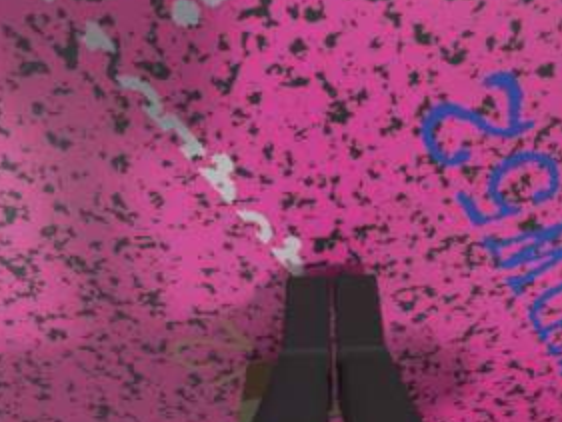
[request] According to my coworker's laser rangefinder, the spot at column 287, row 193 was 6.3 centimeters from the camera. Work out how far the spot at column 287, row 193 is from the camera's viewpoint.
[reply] 6.3 centimeters
